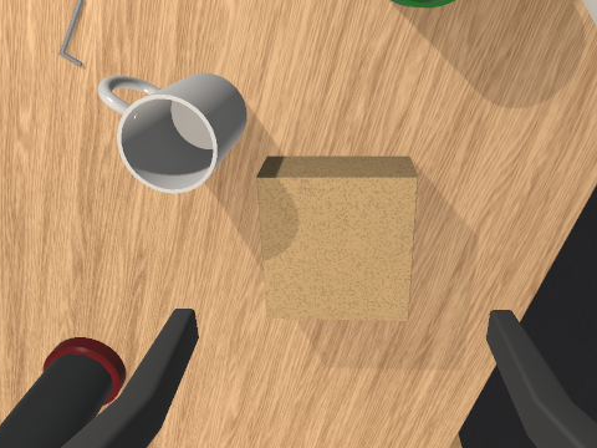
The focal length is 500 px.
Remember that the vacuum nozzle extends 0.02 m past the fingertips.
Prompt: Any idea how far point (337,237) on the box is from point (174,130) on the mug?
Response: roughly 0.18 m

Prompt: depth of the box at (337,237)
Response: roughly 0.435 m

